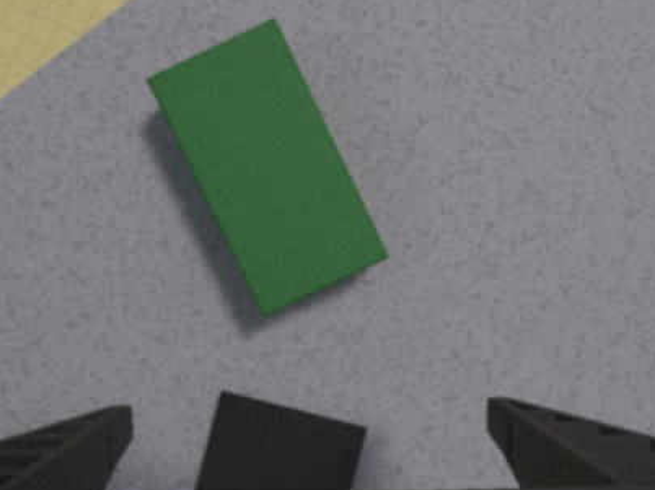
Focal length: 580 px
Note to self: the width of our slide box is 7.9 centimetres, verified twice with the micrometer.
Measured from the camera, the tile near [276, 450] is 21.1 centimetres away.
